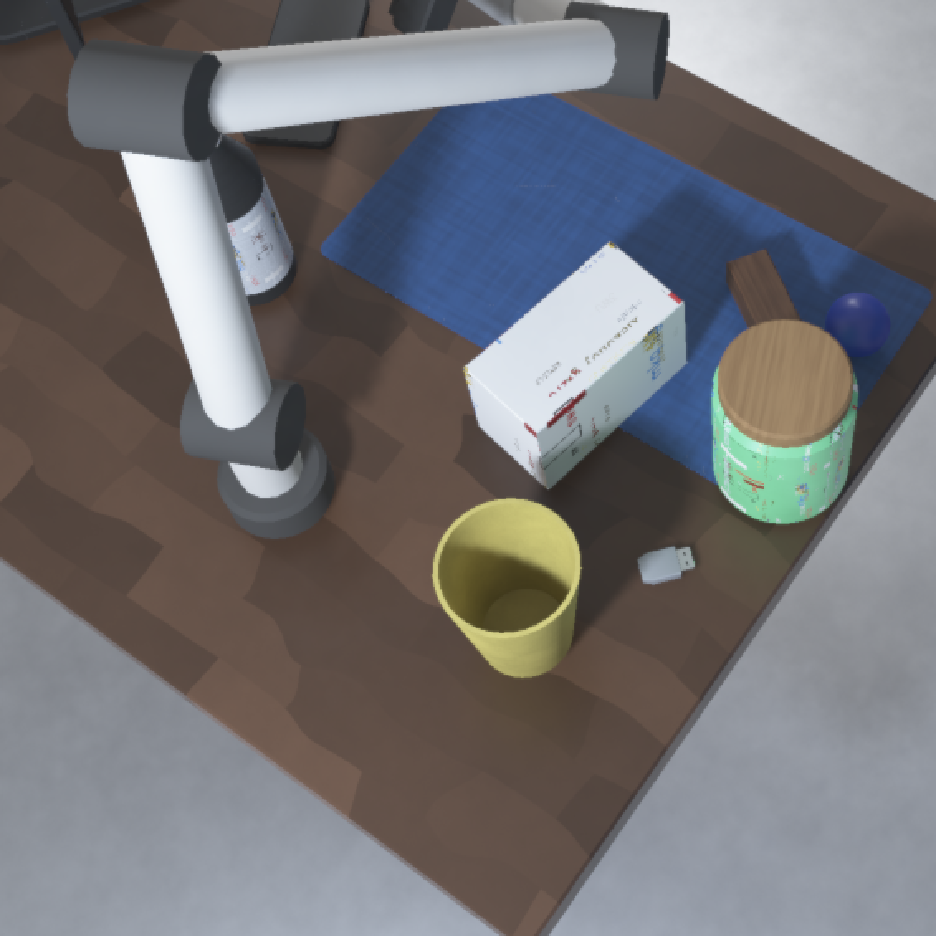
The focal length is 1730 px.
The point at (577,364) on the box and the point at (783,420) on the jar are 14.2 centimeters apart.
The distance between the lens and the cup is 107.5 centimeters.
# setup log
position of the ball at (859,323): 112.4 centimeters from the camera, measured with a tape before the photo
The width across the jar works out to 8.3 centimeters.
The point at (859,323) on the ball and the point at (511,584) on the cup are 27.9 centimeters apart.
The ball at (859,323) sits 112.4 centimeters from the camera.
